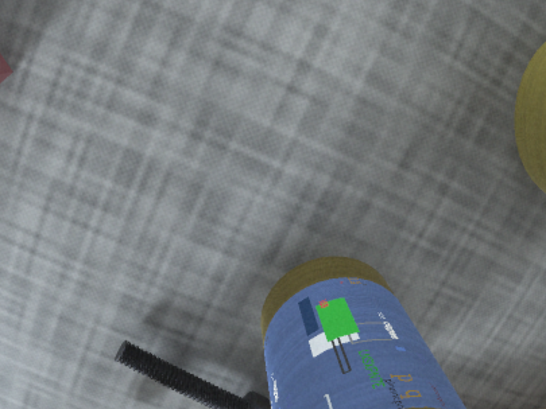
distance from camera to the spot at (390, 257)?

6.1 inches

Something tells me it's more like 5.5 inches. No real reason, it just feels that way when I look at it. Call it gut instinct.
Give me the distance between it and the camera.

6.1 inches

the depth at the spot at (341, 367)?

4 inches

